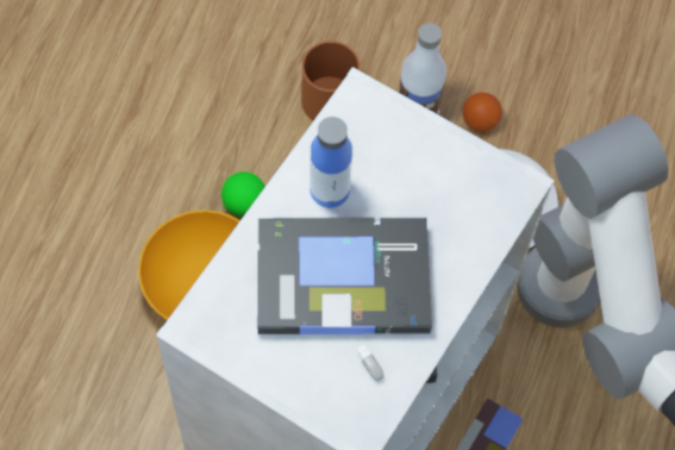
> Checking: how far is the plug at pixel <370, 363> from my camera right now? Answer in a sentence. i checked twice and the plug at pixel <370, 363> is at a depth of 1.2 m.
In camera coordinates, the plug at pixel <370, 363> has a depth of 1.2 m.
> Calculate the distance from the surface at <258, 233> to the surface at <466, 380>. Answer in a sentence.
Going straight from the surface at <258, 233> to the surface at <466, 380> covers 0.45 m.
